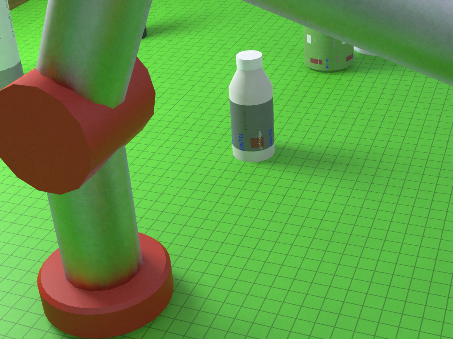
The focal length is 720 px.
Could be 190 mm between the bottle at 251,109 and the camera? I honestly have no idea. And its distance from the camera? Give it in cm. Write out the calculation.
True size: about 13.4 cm
Edges: (249, 50), (253, 161)
Size in the image = sqrt((253 - 249)^2 + (161 - 50)^2) = 111 px
Distance from the camera = focal length * true size / size in the image = 720 * 13.4 / 111 = 86.9 cm
